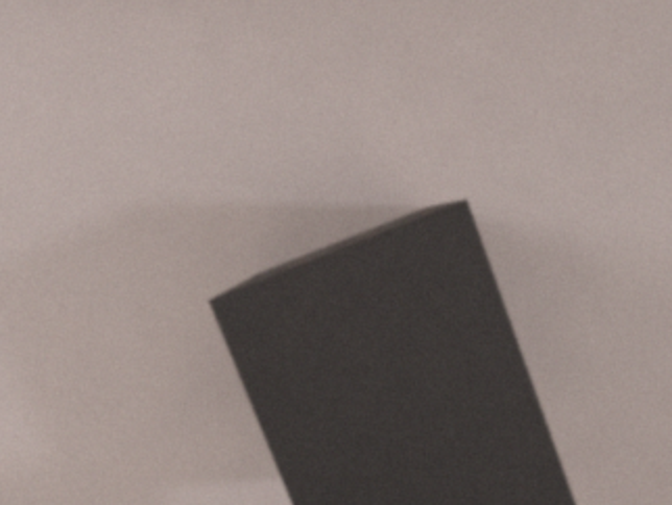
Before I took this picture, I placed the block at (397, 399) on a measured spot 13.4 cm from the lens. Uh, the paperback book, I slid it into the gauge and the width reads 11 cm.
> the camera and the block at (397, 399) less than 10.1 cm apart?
No.
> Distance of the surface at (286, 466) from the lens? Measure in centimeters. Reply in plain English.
Measured from the camera, the surface at (286, 466) is 13.5 cm away.
